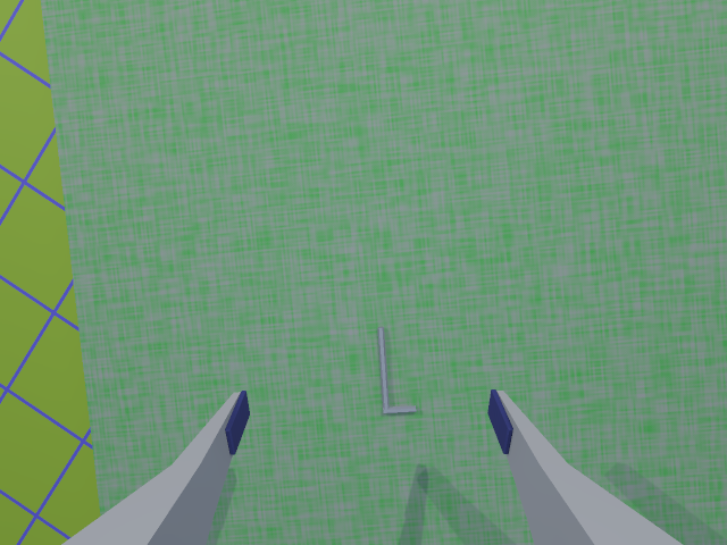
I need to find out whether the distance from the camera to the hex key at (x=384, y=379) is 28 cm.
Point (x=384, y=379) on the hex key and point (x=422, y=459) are 4 cm apart.
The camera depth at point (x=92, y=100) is 19 cm.
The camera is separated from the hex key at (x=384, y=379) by 18 cm.
